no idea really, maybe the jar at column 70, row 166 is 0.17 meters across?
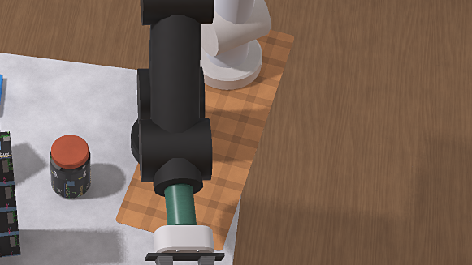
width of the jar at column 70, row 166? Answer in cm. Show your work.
Distance from the camera ≈ 257.8 cm
Edges: (50, 166), (90, 166)
Apparent size = 90 − 50 = 40 px
Focal length ≈ 1440 px
Actual size = distance from the camera × apparent size / focal length = 257.8 × 40 / 1440 = 7.2 cm
